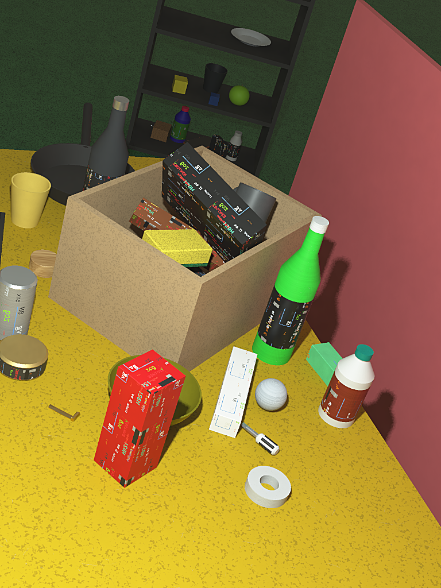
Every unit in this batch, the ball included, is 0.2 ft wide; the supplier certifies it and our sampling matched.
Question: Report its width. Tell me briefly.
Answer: 0.2 ft wide.

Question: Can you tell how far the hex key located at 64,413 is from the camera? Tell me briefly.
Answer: 5.5 ft.

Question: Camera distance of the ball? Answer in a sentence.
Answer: That's 5.9 ft.

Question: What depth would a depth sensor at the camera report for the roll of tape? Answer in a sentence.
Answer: That's 5.4 ft.

